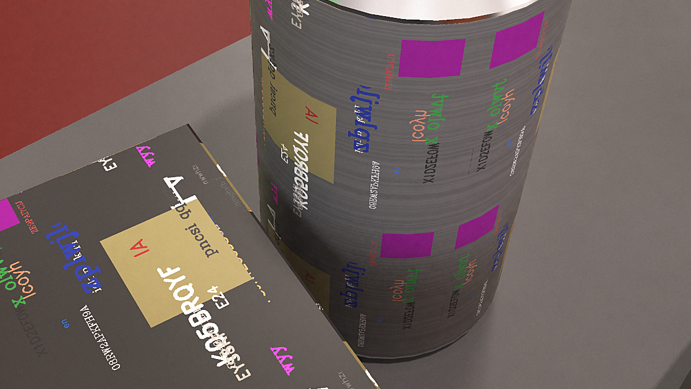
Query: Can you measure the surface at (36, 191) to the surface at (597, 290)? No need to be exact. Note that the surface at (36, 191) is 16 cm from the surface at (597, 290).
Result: 16 cm
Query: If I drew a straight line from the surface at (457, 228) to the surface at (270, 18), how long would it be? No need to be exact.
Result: ~7 cm
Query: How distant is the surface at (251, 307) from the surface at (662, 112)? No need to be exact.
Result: ~20 cm
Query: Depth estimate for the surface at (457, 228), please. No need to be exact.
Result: ~23 cm
